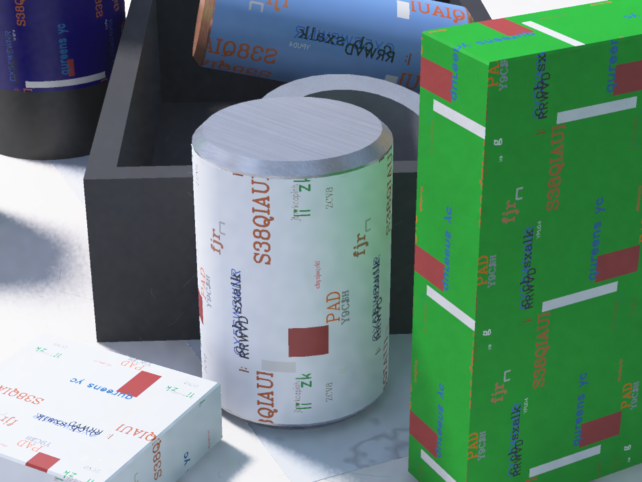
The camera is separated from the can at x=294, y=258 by 19in.
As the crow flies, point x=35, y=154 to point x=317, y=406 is 12.4in.
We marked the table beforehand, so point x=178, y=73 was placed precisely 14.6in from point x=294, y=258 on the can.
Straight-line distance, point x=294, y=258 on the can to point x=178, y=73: 14.6in.
